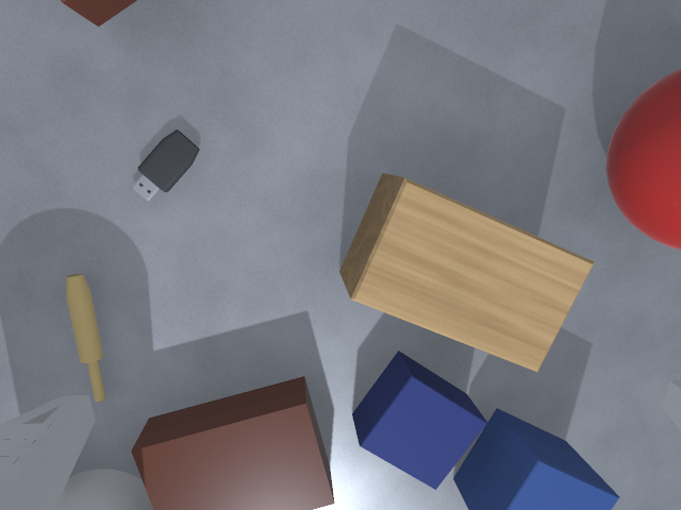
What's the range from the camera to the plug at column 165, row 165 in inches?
7.1
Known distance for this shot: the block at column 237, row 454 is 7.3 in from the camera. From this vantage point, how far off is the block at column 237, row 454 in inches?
7.3
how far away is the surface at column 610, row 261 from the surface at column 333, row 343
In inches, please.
4.9
